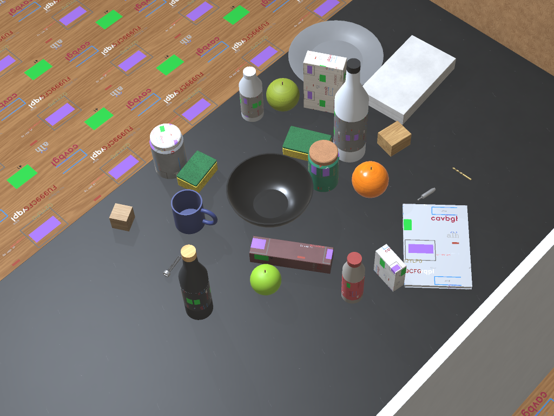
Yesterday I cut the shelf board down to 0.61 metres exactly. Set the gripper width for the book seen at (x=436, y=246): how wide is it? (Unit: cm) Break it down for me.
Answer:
Depth ~ 220.8 cm
Edge pixels: (403, 247), (469, 246)
Size in pixels = sqrt((469 - 403)**2 + (247 - 246)**2) = 66 px
Focal length ~ 1000 px
Physical size = depth * size in pixels / focal length = 220.8 * 66 / 1000 = 14.6 cm
